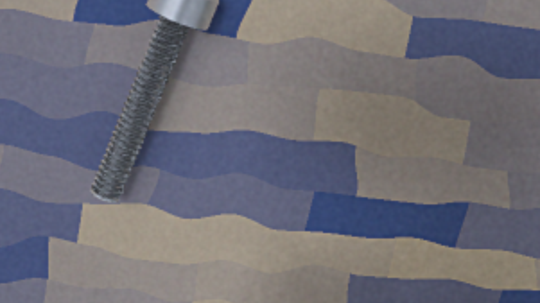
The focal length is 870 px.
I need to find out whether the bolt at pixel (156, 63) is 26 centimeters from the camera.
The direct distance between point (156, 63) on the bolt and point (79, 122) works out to 2.8 centimeters.
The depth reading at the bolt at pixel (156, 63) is 20 centimeters.
